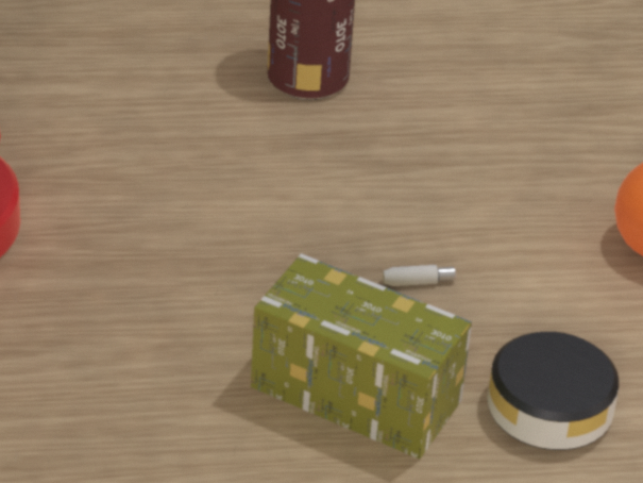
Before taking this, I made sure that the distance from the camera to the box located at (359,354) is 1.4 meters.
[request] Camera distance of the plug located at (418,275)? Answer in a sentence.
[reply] The z-distance from the camera to the plug located at (418,275) is 1.56 meters.
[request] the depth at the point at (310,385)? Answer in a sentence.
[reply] The camera sees the point at (310,385) at a depth of 1.44 meters.
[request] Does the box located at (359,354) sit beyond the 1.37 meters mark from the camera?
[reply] Yes.
